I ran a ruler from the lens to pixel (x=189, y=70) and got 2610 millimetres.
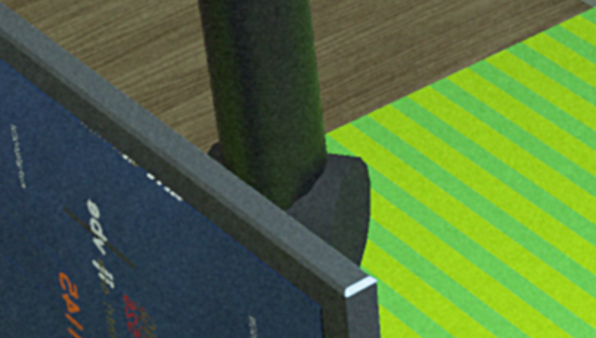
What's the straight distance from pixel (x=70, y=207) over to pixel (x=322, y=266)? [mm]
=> 102
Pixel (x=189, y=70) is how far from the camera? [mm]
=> 2610
